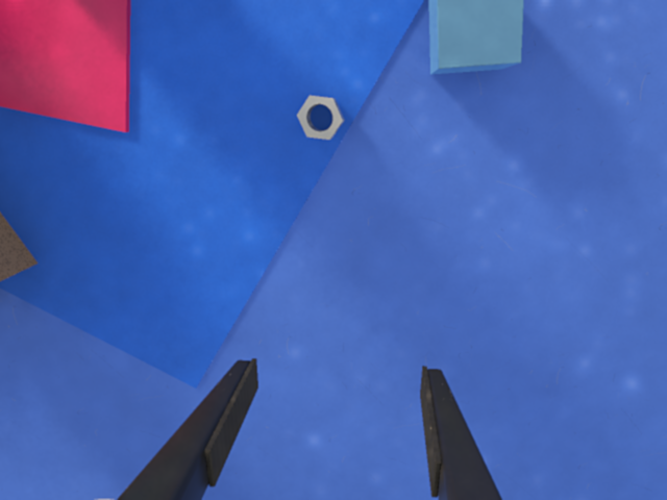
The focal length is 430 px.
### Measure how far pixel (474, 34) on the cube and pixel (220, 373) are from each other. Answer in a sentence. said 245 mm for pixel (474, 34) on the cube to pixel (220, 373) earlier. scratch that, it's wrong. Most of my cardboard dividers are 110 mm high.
It comes to 234 mm.

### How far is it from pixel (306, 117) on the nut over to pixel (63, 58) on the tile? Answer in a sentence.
I get 122 mm.

